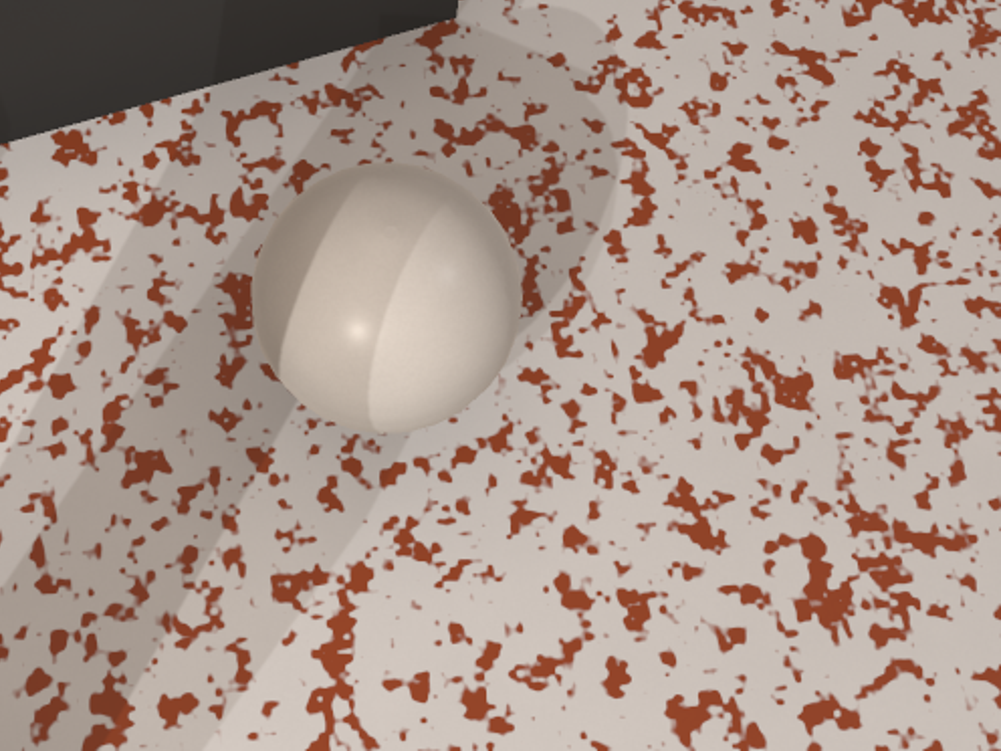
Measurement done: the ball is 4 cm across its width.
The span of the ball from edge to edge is 4 cm.
